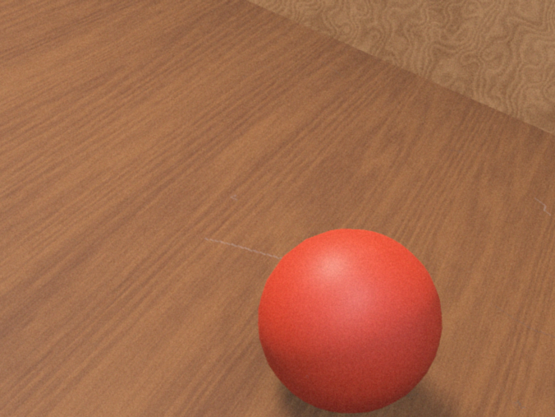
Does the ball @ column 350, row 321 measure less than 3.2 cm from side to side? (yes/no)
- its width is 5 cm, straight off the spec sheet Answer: No.
